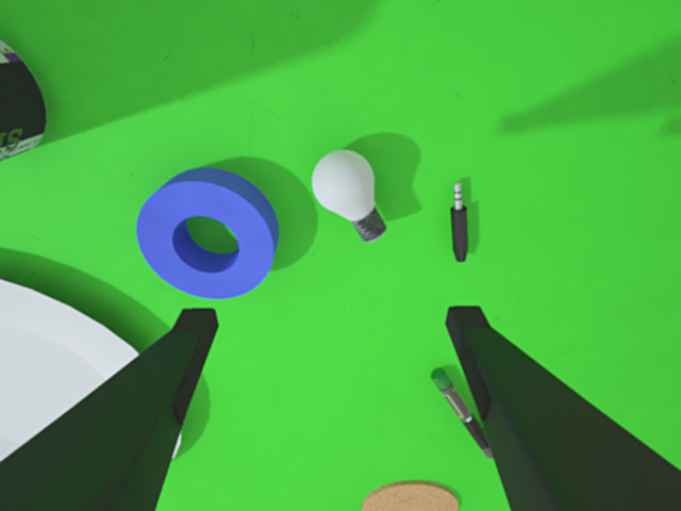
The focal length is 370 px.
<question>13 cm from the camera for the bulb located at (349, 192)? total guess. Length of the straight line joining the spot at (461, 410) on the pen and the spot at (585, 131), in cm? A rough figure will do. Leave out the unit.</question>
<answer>19</answer>
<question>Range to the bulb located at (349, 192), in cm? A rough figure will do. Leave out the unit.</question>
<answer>16</answer>
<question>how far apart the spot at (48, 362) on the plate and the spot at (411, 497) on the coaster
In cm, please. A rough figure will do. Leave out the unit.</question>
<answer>31</answer>
